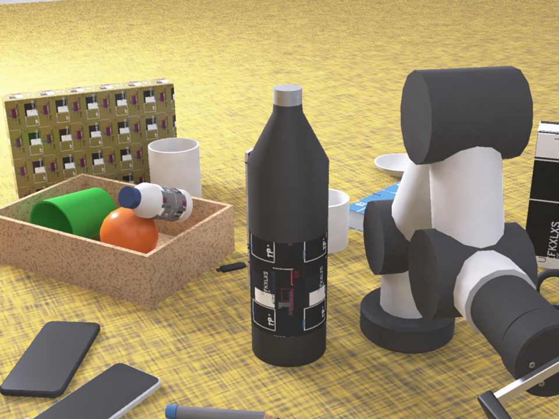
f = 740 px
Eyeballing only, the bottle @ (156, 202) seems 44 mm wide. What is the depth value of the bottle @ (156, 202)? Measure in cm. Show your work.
Real size ≈ 4.6 cm
Edges: (153, 218), (157, 185)
Size in pixels = √((157 - 153)² + (218 - 185)²) = 33 px
Depth = focal length · real size / size in pixels = 740 · 4.6 / 33 = 103.2 cm
